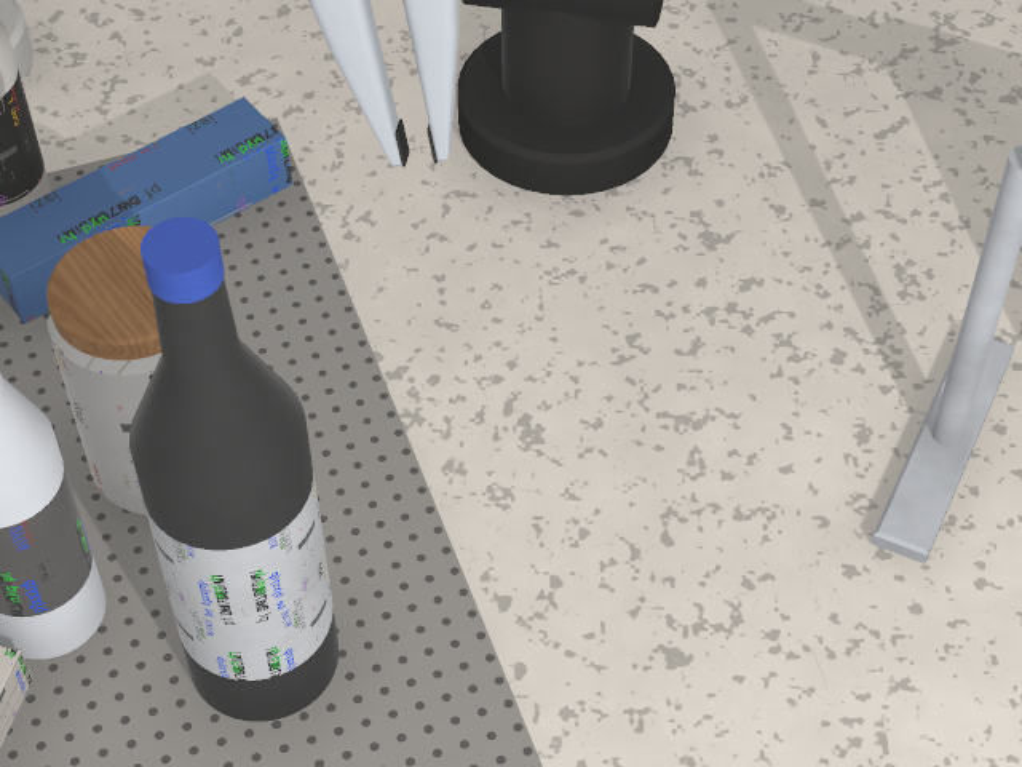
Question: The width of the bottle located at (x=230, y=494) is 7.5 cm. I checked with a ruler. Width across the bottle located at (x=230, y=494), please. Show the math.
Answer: Actual span = 7.5 cm, as given
Answer: 7.5 cm
